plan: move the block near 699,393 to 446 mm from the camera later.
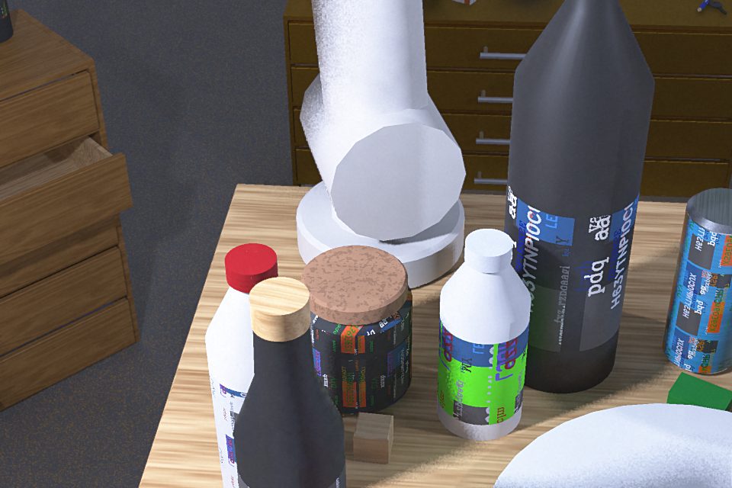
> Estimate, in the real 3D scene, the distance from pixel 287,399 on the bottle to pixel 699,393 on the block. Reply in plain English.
About 361 mm.
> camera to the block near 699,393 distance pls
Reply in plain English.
The block near 699,393 sits about 854 mm away.
